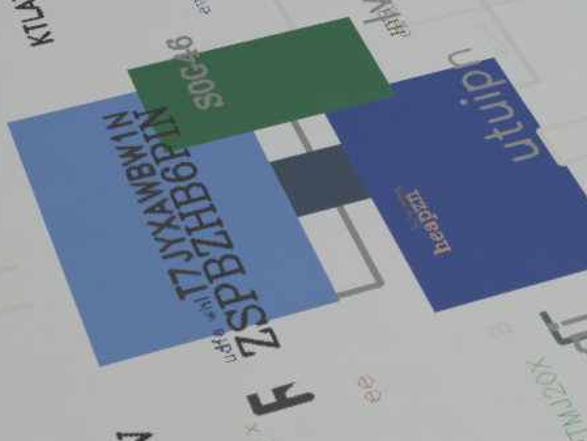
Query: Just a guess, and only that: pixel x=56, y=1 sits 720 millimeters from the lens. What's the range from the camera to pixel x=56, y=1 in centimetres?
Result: I'd say 67.8 cm.
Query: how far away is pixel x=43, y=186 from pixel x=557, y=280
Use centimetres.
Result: Somewhere around 16.2 cm.
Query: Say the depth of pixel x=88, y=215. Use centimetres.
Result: 60.8 cm, roughly.
